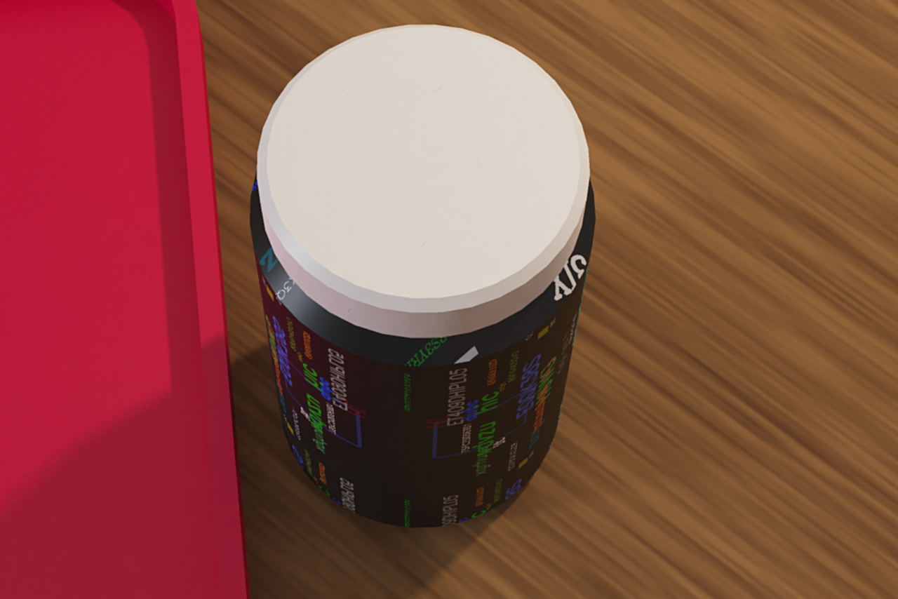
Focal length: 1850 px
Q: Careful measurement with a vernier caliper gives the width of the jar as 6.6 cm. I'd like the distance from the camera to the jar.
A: approximately 34.1 cm
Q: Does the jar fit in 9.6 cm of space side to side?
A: yes
